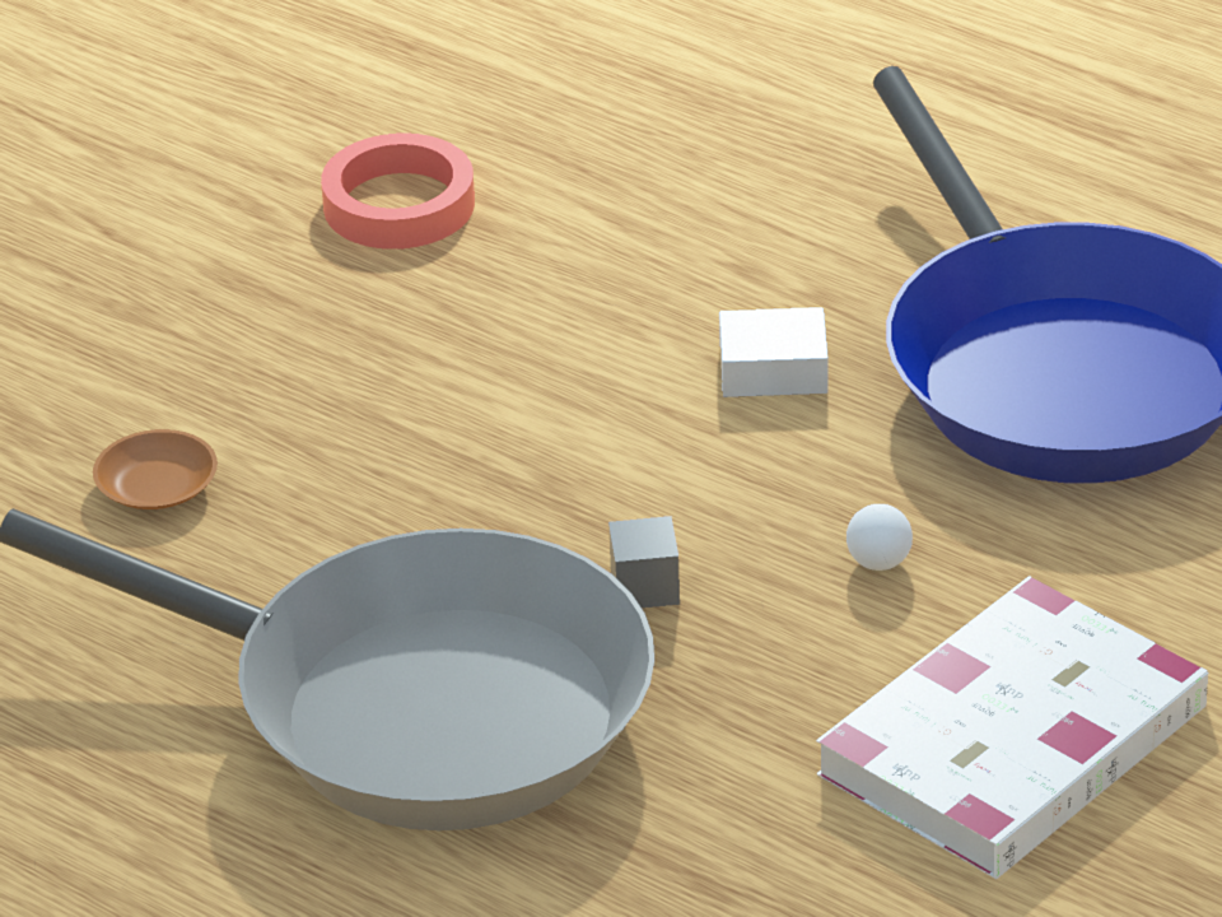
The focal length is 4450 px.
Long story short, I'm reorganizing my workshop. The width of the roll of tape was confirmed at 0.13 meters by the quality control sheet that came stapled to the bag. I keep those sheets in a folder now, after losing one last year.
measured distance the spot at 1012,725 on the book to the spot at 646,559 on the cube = 0.32 meters
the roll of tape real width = 0.13 meters
